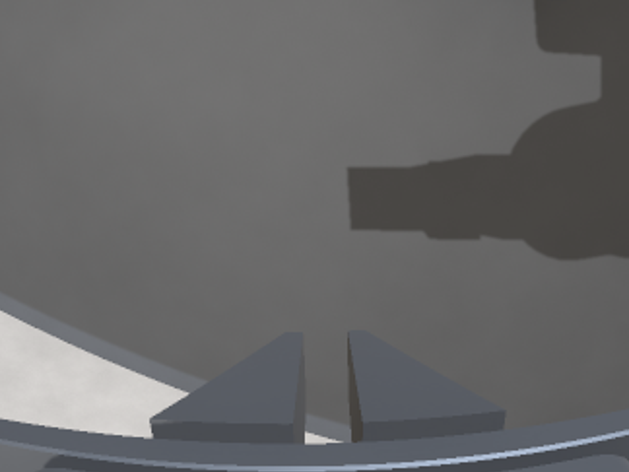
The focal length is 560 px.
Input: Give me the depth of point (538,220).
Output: That's 20.8 cm.
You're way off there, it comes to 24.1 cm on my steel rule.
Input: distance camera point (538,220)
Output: The depth is 24.1 cm.
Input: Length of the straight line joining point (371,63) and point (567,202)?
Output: 10.9 cm
